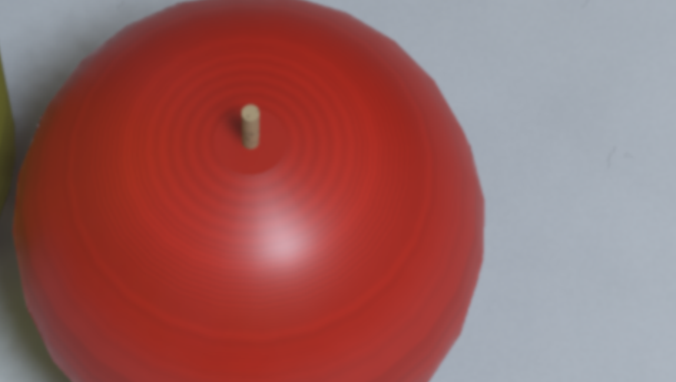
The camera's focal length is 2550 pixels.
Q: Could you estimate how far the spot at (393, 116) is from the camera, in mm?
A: 382
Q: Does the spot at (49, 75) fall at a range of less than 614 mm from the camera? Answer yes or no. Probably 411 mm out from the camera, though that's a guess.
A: yes
